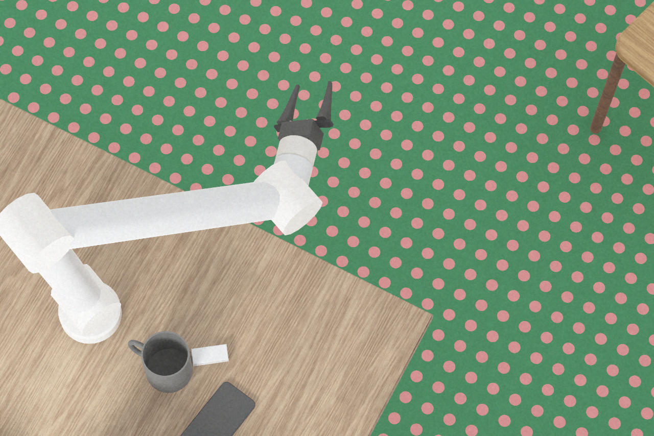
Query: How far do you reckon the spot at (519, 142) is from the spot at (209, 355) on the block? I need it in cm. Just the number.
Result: 141
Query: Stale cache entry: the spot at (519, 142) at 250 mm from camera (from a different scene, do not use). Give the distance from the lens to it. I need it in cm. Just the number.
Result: 469
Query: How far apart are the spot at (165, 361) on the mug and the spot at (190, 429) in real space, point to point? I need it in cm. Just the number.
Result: 14
